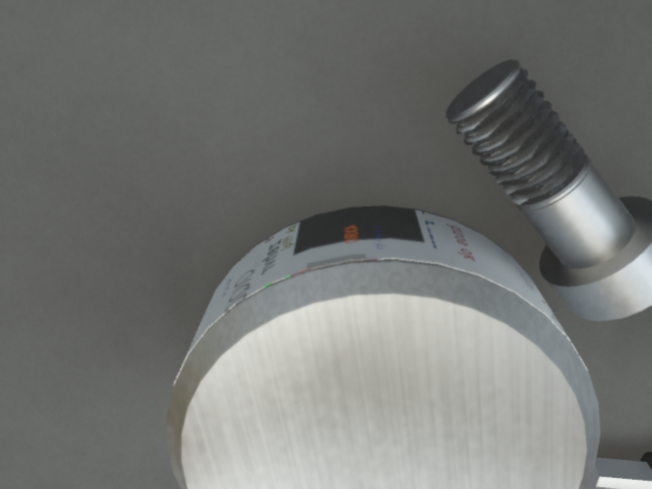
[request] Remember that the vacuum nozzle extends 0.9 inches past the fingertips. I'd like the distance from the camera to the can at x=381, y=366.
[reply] 3.9 inches
